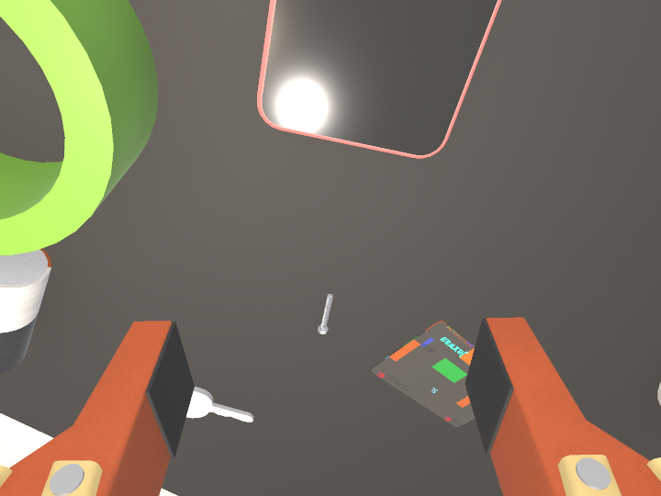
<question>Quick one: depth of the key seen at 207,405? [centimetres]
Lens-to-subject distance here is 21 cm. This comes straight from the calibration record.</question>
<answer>21 centimeters.</answer>
